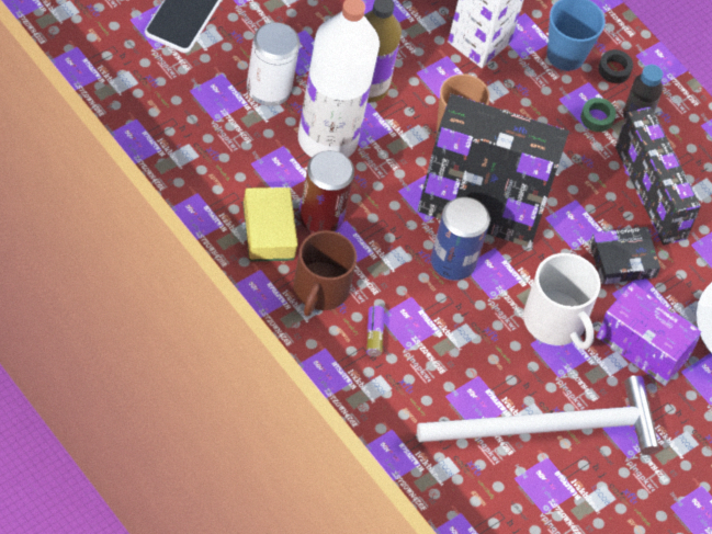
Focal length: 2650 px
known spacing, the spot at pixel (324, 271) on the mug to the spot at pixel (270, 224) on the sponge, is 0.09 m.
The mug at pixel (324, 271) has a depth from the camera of 3.32 m.
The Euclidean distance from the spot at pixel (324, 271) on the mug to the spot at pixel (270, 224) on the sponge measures 0.09 m.
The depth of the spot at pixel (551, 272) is 3.31 m.
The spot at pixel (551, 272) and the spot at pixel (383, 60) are 0.35 m apart.
